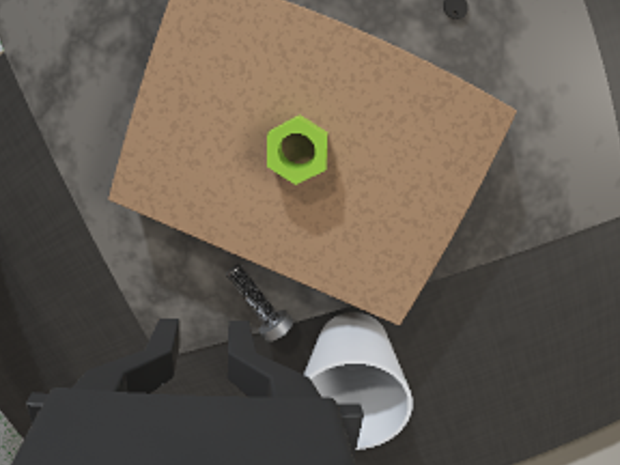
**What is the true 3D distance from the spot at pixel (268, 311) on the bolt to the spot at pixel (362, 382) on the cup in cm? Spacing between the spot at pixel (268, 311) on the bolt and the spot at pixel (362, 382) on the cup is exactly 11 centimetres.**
11 centimetres

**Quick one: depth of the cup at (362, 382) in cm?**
41 centimetres

